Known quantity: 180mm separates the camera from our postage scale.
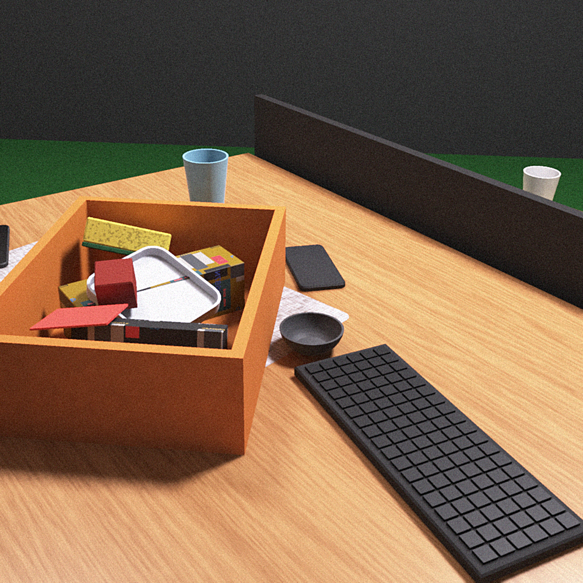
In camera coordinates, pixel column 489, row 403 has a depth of 922mm.
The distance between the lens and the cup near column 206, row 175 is 1335mm.
